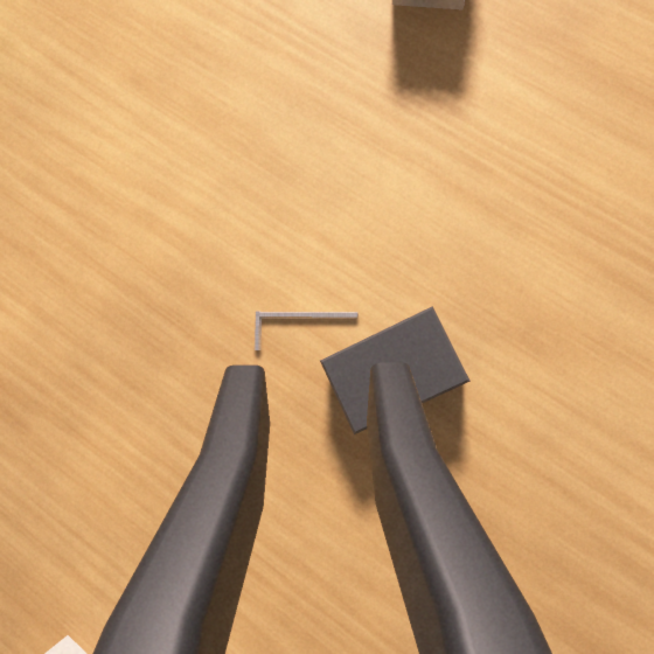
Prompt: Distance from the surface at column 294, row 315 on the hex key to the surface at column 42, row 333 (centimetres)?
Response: 12.8 cm.

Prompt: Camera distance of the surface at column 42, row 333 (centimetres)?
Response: 25.6 cm.

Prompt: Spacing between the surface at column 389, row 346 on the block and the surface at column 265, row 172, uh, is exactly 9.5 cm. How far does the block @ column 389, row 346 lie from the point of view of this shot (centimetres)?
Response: 18.7 cm.

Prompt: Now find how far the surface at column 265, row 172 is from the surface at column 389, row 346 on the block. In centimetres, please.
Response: 9.5 cm.

